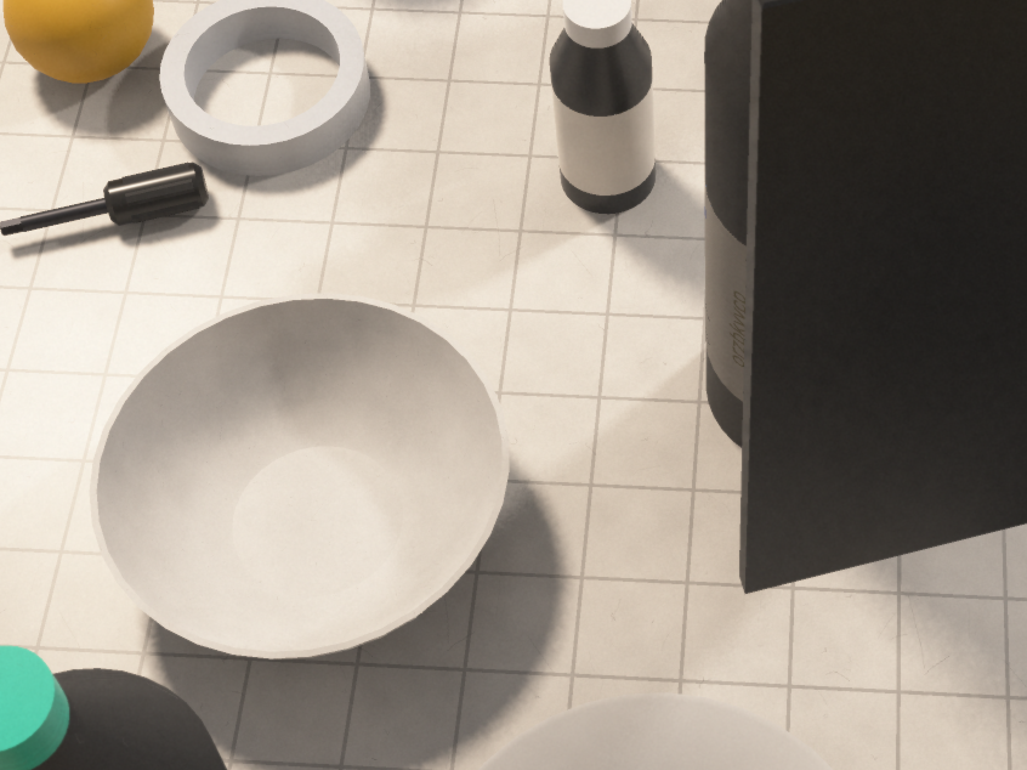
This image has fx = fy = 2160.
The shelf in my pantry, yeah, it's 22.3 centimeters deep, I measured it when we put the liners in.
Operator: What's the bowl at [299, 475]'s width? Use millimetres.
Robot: About 174 mm across.
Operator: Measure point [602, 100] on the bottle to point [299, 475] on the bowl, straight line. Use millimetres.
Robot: Around 213 mm.
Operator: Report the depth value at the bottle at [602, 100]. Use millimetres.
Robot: I'd say 962 mm.
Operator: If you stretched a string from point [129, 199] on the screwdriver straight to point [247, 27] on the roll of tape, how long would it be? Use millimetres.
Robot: Around 122 mm, point to point.
